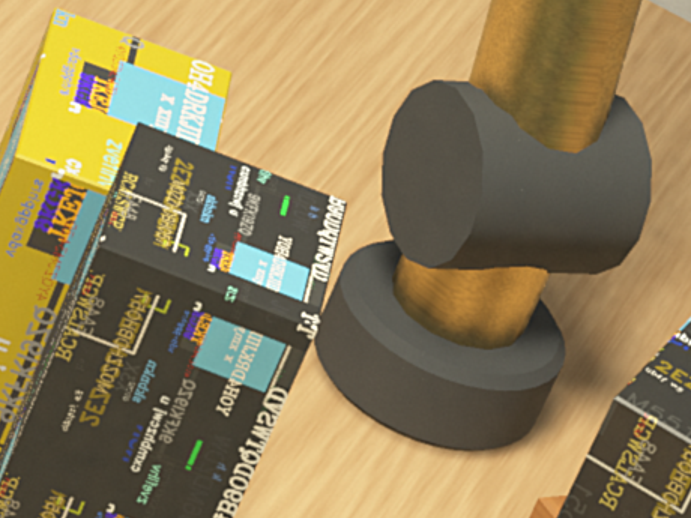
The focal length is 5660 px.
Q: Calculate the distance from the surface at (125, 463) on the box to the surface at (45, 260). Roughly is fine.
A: 0.1 meters.
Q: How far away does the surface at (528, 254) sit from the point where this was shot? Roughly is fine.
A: 2 meters.
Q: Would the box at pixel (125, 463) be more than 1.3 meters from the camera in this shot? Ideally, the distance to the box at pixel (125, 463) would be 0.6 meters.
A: Yep.
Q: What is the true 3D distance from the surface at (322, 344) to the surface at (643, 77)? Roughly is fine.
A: 0.3 meters.
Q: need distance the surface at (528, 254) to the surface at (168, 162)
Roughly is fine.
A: 0.3 meters.
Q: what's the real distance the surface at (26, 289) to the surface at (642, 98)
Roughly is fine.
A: 0.5 meters.
